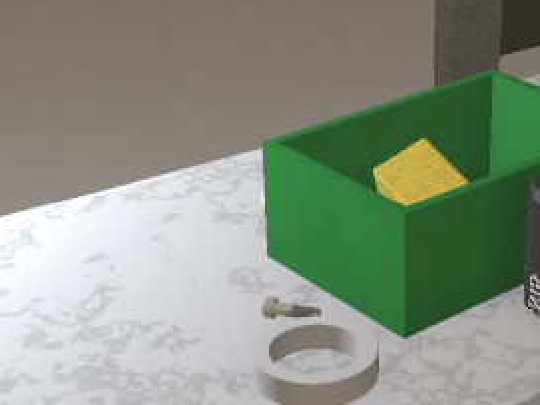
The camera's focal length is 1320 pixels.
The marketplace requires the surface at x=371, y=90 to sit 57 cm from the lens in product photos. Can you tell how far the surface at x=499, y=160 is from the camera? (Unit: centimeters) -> 140 cm
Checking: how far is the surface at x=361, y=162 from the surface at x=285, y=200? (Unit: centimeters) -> 11 cm
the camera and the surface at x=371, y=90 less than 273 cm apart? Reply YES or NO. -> NO
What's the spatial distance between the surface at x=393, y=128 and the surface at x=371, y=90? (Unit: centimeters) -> 245 cm
